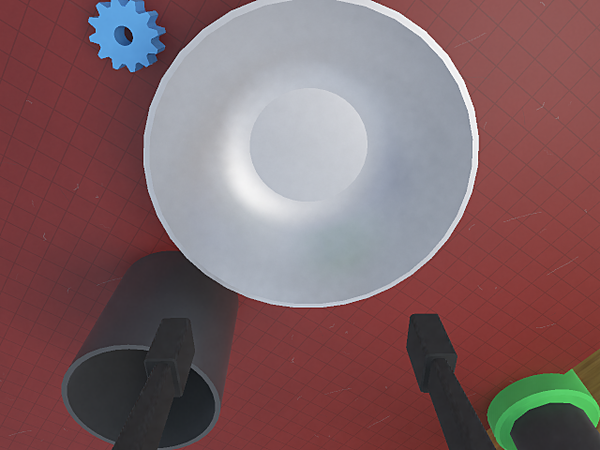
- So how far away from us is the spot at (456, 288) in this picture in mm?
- 328 mm
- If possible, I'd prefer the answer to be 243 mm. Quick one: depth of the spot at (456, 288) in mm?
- 328 mm
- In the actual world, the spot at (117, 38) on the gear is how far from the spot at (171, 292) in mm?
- 147 mm
